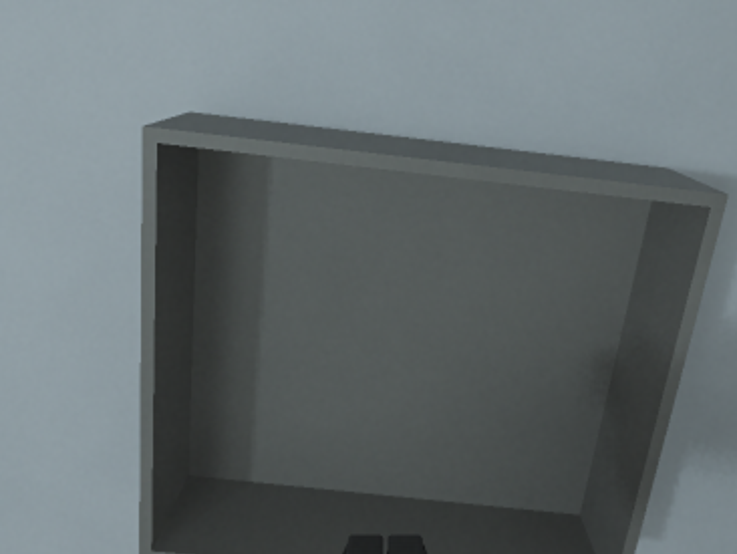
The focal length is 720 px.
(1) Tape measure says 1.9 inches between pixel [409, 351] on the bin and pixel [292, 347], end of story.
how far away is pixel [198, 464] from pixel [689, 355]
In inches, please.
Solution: 8.5 inches
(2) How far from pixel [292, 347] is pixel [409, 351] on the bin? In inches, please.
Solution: 1.9 inches
